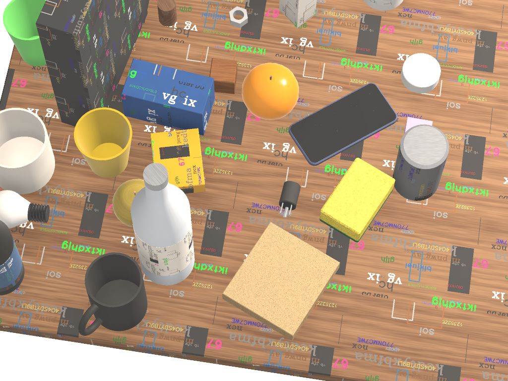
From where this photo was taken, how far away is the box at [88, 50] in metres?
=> 1.98 m.
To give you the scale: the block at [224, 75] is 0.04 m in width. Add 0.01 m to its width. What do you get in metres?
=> 0.05 m.
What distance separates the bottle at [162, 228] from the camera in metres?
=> 2.01 m.
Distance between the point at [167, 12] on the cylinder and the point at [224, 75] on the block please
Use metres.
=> 0.14 m.
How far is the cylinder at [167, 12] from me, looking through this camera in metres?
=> 2.33 m.
